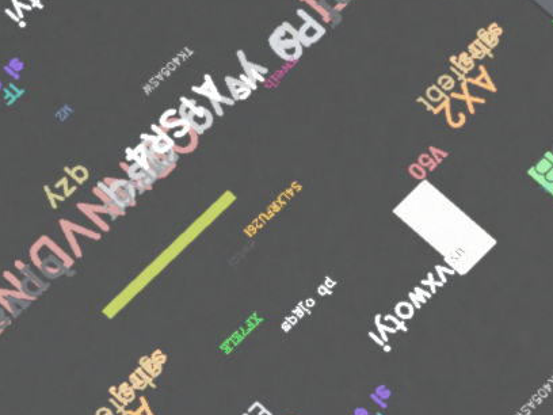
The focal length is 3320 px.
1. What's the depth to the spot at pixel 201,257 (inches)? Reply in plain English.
21 inches or so.
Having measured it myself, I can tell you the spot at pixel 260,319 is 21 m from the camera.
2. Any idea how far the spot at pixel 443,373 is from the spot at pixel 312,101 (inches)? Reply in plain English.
Roughly 2 inches in a straight line.
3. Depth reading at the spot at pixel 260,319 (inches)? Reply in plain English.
That 21 m doesn't fit this picture. I'd estimate 21 inches.
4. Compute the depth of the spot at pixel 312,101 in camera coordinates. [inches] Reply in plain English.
21 inches.
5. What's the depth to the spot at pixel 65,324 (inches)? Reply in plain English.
Looks like 21 inches.
